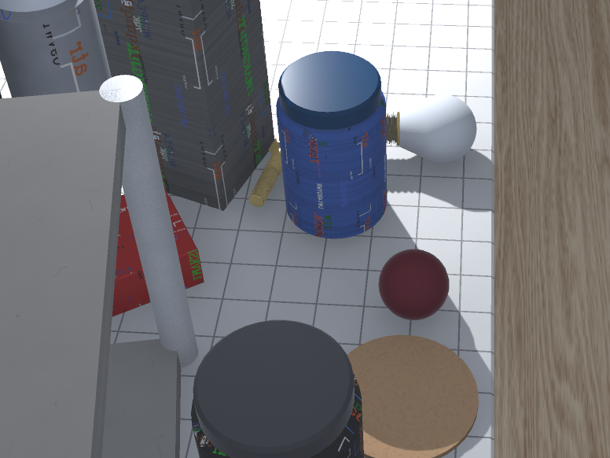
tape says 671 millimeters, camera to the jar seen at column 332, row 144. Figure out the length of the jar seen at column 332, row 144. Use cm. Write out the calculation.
Distance from the camera ~ 67.1 cm, as given
Edge pixels: (329, 51), (333, 237)
Size in pixels = sqrt((333 - 329)**2 + (237 - 51)**2) = 186 px
Focal length ~ 1090 px
Actual size = distance from the camera * size in pixels / focal length = 67.1 * 186 / 1090 = 11.5 cm
